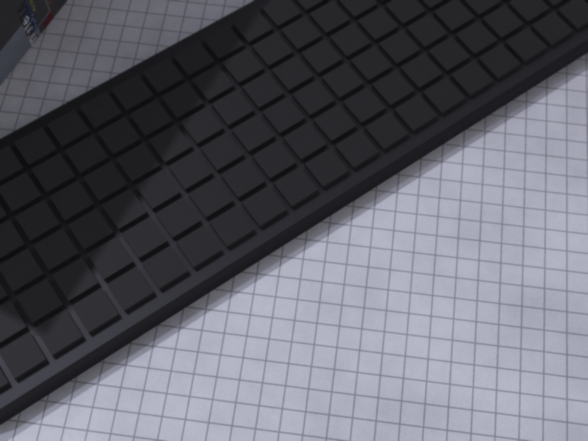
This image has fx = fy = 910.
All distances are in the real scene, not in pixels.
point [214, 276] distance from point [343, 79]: 12.8 centimeters
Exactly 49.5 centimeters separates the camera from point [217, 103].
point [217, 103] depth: 49.5 centimeters
